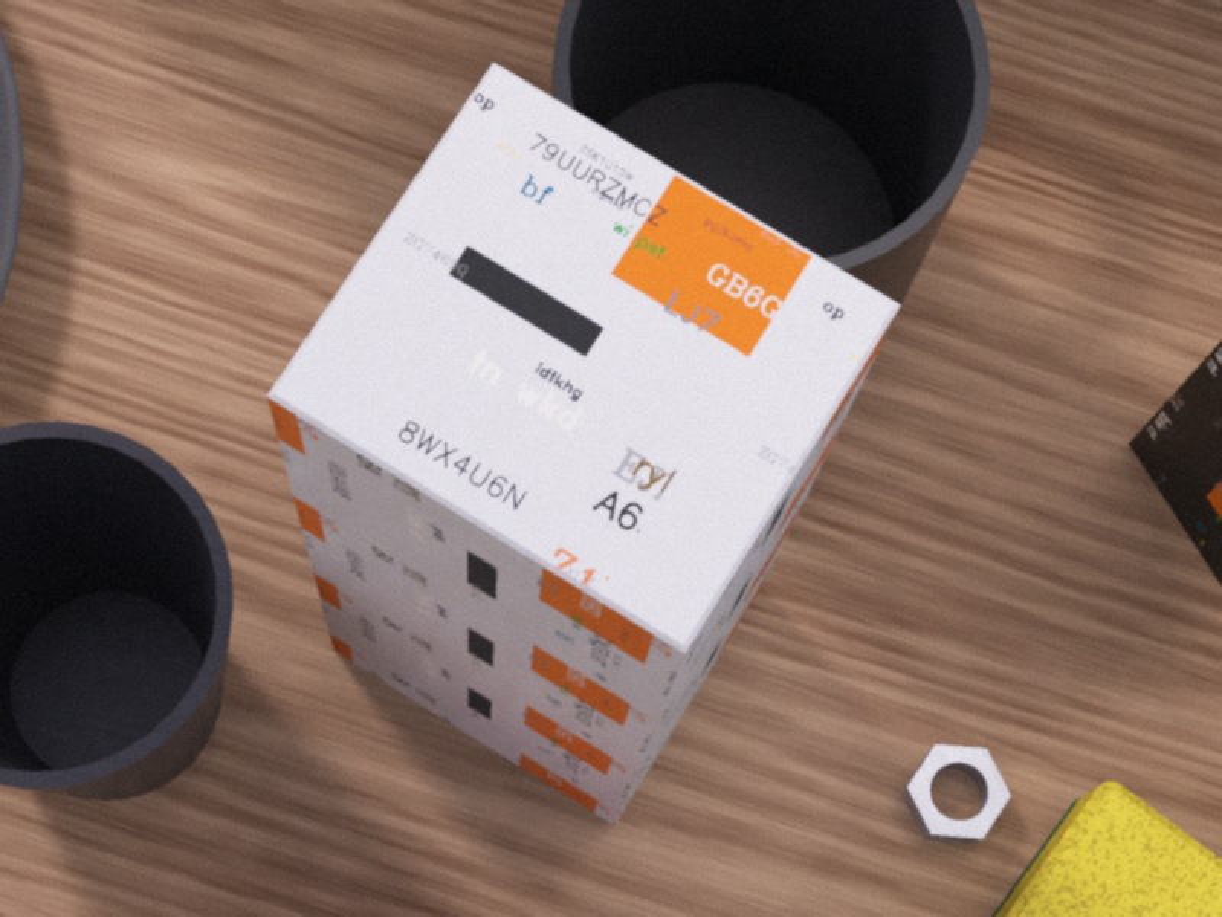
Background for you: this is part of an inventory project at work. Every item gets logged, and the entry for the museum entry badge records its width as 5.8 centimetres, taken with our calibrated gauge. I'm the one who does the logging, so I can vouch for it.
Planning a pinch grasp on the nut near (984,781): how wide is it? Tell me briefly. Probably around 1.9 centimetres.
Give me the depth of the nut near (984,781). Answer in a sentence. I'd estimate 59.8 centimetres.
